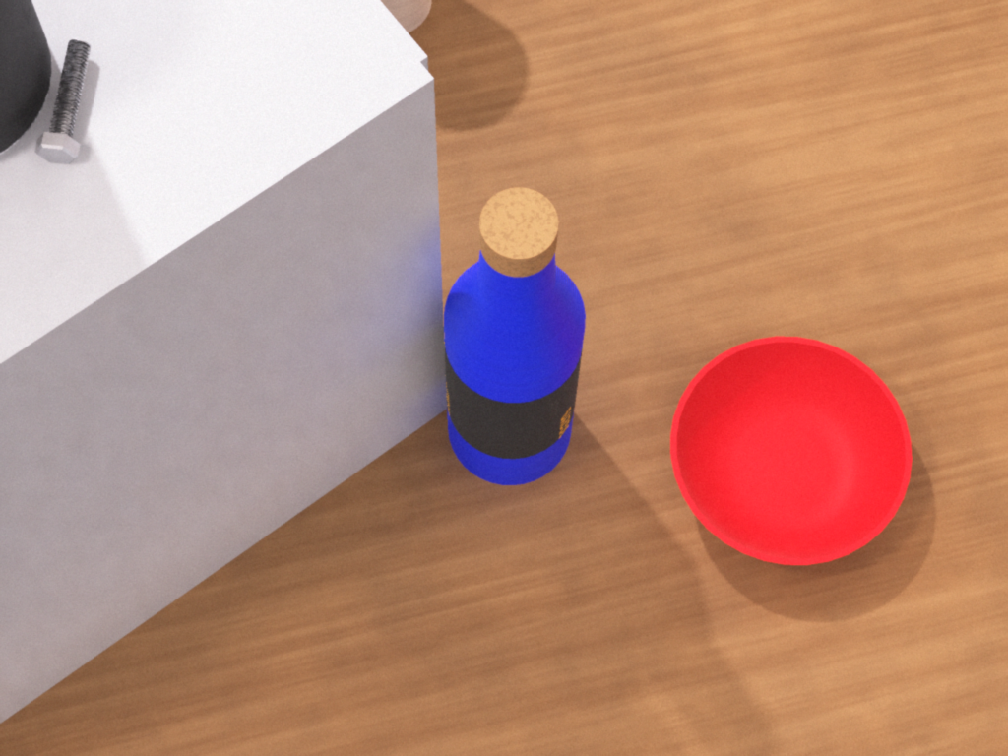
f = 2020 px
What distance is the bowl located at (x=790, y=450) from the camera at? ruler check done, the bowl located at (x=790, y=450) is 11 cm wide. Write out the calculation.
Physical size: about 11.0 cm (your figure)
Edge pixels: (670, 450), (911, 450)
Size in pixels = 911 - 670 = 241 px
Distance = focal length * physical size / size in pixels = 2020 * 11.0 / 241 = 92.2 cm
